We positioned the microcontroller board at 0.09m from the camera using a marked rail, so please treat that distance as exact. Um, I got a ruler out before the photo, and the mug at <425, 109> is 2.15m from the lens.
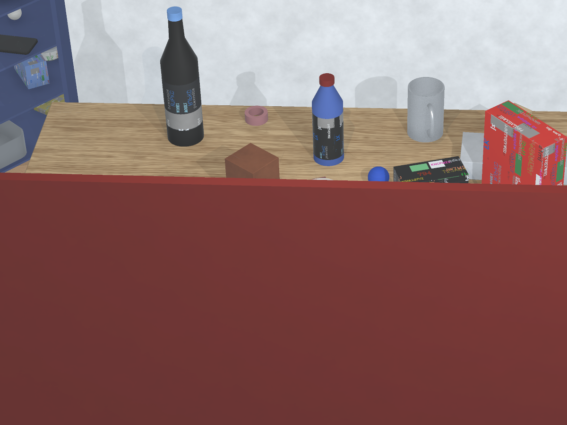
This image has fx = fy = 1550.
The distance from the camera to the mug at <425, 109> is 2.15m.
